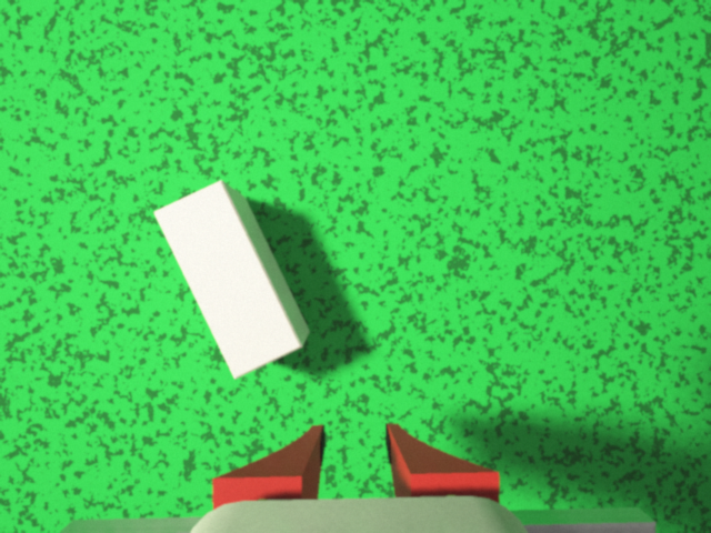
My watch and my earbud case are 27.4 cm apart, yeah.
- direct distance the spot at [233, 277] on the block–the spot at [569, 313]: 16.6 cm
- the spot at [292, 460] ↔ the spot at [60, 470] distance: 18.8 cm
